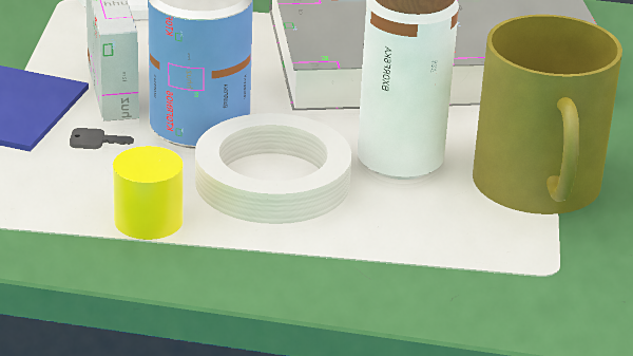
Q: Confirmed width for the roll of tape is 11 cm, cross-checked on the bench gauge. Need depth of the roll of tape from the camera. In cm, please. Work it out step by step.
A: Actual size = 11.0 cm (as stated)
Opposite edges: (195, 168), (350, 168)
Size in pixels = 350 − 195 = 155 px
Focal length ≈ 1720 px
Depth = focal length × actual size ÷ size in pixels = 1720 × 11.0 ÷ 155 = 122.1 cm
